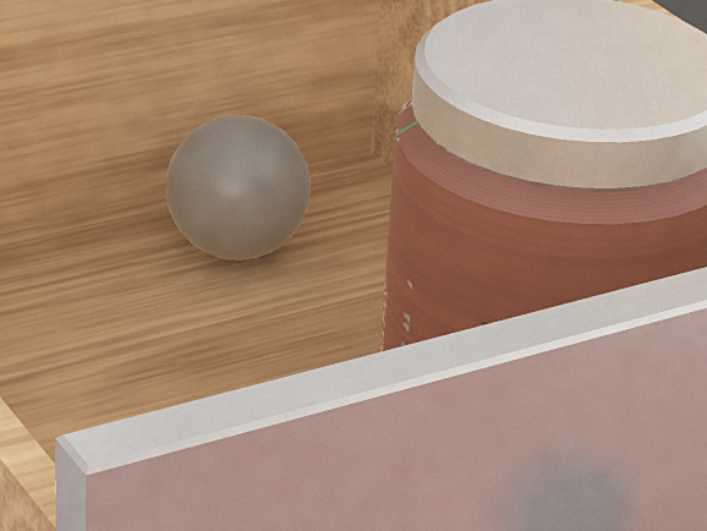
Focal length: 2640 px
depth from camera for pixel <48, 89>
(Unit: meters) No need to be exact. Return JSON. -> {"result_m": 0.72}
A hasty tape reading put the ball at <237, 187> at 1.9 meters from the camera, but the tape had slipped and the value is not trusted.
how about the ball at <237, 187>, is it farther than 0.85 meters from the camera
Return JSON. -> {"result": false}
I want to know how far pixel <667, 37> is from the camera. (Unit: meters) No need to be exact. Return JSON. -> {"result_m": 0.6}
